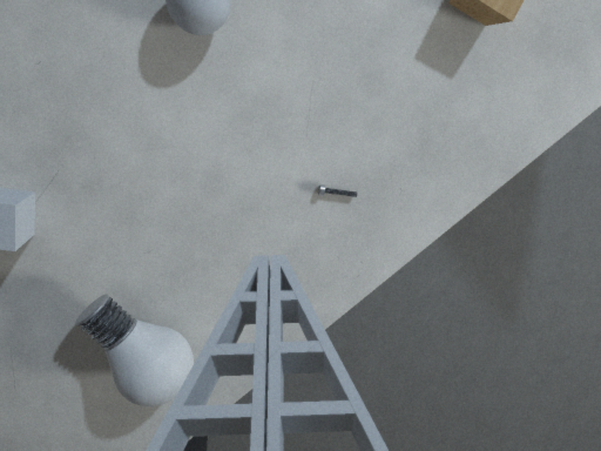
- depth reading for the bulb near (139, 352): 27.4 cm
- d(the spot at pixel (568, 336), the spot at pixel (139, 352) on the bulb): 141.9 cm
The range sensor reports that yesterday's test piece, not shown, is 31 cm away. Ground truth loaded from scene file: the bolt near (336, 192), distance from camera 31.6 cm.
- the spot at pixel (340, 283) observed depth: 34.8 cm
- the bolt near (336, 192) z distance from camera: 31.6 cm
